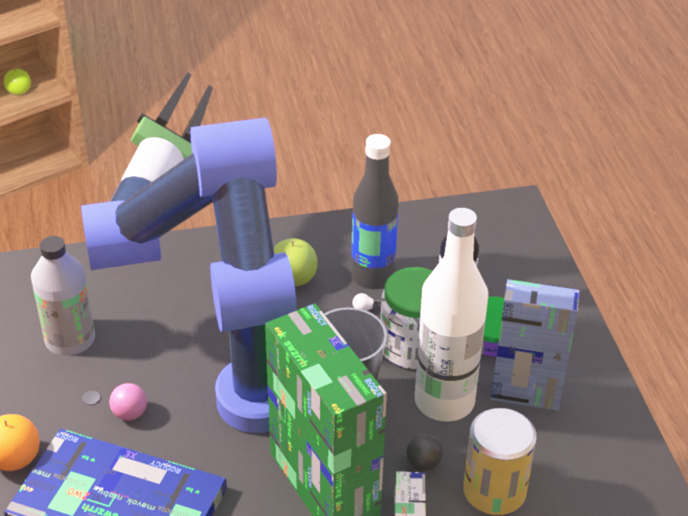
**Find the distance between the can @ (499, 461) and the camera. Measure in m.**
Around 1.41 m.

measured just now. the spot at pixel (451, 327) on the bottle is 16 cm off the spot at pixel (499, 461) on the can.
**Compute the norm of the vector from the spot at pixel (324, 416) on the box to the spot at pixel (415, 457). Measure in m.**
Around 0.22 m.

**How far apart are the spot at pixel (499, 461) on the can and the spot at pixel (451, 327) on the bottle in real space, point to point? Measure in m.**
0.16 m.

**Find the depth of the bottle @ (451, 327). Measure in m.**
Around 1.44 m.

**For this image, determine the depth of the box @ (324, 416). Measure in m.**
Around 1.29 m.

